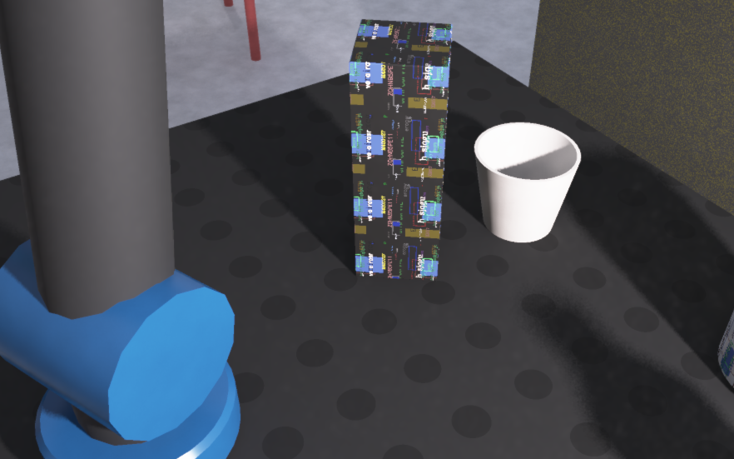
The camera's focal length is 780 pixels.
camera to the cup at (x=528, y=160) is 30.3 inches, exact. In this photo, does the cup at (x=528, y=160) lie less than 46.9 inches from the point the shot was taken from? Yes
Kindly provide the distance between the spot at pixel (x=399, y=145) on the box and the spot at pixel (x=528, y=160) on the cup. It comes to 8.1 inches.
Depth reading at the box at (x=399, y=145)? 24.2 inches from the camera.
